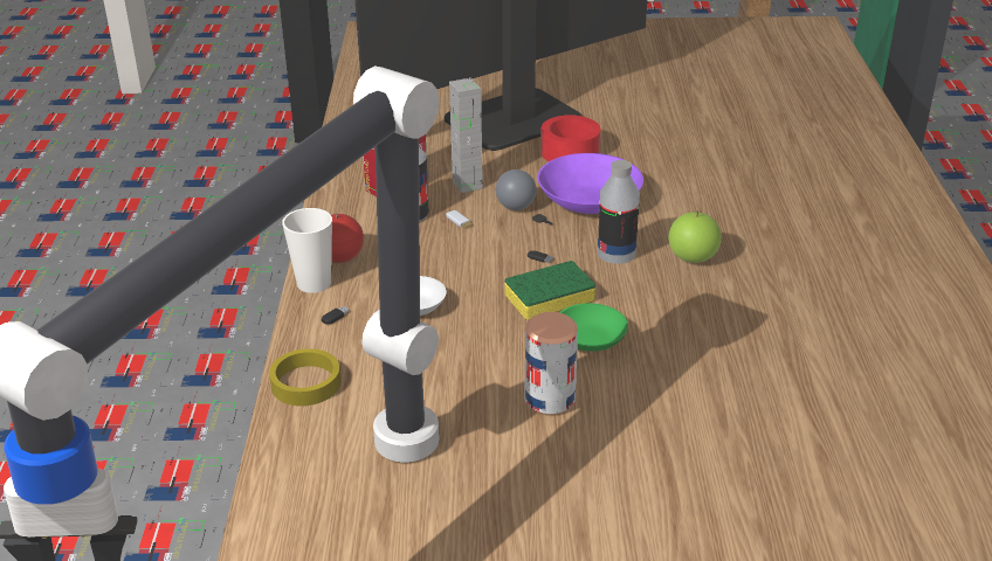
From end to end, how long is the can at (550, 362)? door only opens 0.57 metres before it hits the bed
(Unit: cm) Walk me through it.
Distance from the camera ≈ 156.3 cm
Endpoints: (551, 312), (551, 414)
Span in the image = 414 − 312 = 102 px
Focal length ≈ 1230 px
Physical span = distance from the camera × span in the image / focal length = 156.3 × 102 / 1230 = 13.0 cm
